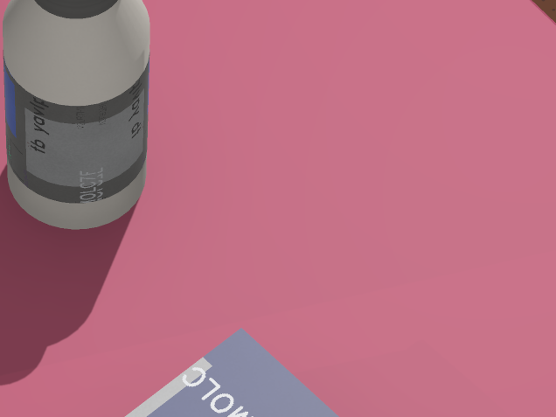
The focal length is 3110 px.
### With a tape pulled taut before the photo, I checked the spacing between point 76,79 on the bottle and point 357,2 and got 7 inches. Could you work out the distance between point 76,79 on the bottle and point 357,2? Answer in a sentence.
You said it's 7 inches.

